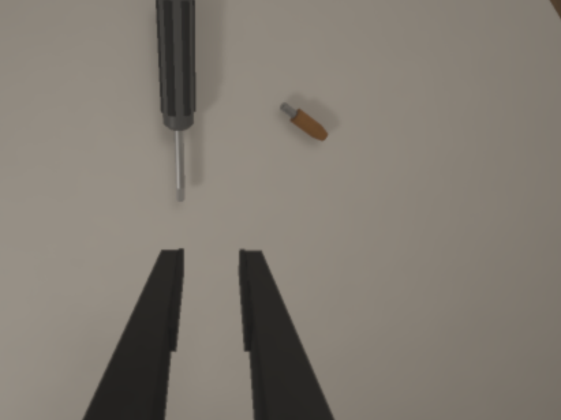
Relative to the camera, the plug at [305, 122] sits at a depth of 27 centimeters.
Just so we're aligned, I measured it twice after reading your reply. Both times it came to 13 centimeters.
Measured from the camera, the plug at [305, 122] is 13 centimeters away.
